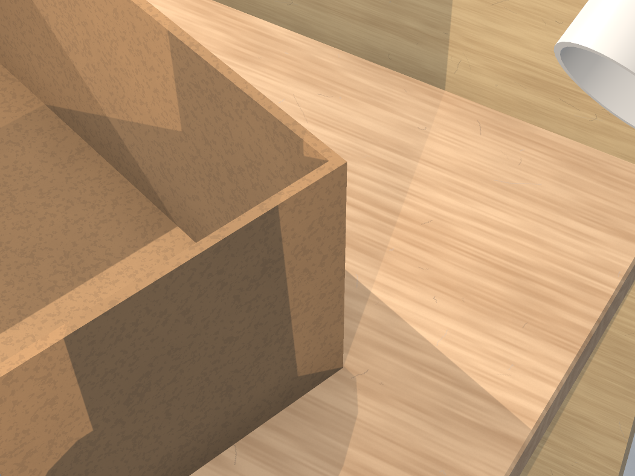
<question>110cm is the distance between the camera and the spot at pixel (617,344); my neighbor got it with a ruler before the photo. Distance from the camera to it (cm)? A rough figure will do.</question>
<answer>110cm</answer>
